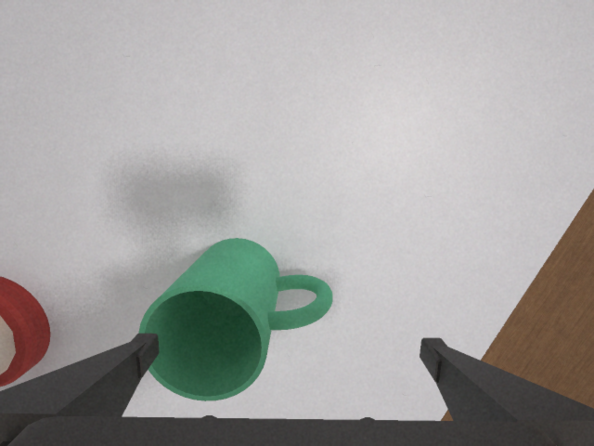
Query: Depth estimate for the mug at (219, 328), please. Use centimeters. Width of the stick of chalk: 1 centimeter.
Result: Approximately 22.4 centimeters.
